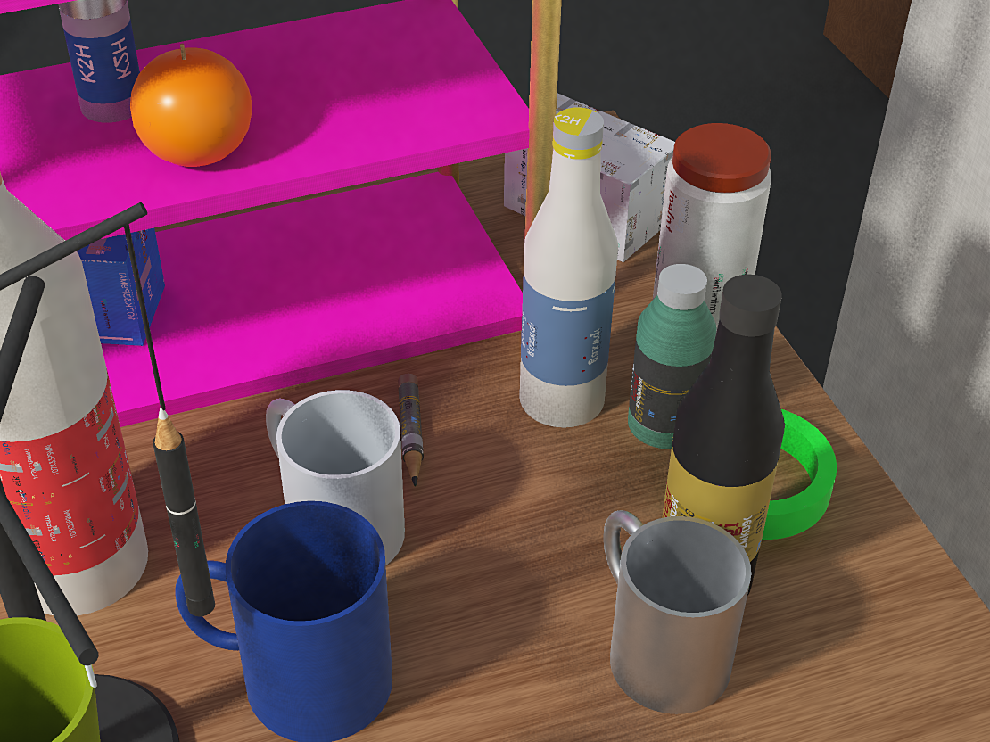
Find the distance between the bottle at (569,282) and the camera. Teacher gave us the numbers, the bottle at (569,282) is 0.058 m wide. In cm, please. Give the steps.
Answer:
Physical span ~ 5.8 cm (given)
Edges: (523, 265), (615, 269)
Span in the image = sqrt((615 - 523)**2 + (269 - 265)**2) = 92 px
Focal length ~ 1450 px
Distance from the camera = focal length * physical span / span in the image = 1450 * 5.8 / 92 = 91.4 cm
